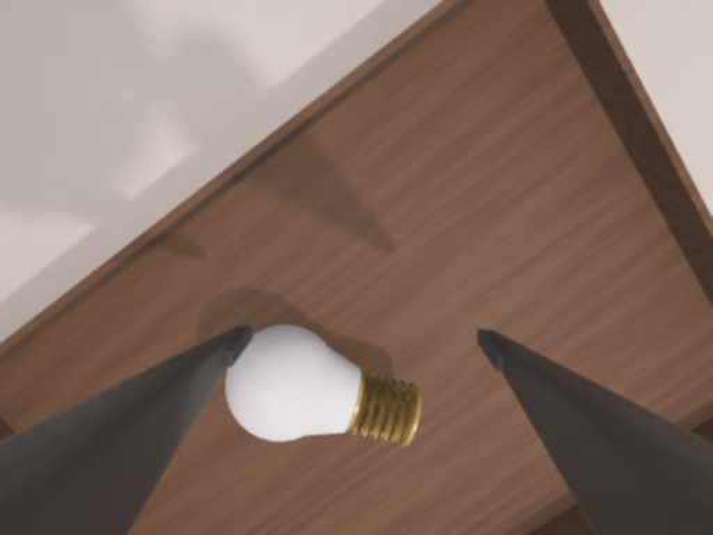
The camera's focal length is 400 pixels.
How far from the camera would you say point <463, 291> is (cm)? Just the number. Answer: 18.1
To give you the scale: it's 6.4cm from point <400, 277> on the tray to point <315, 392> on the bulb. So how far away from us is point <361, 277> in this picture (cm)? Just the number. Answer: 18.2
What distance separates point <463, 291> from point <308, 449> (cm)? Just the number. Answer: 10.7
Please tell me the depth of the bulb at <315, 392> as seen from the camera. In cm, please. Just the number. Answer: 14.8
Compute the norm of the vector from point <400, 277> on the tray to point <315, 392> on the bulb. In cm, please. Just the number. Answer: 6.4
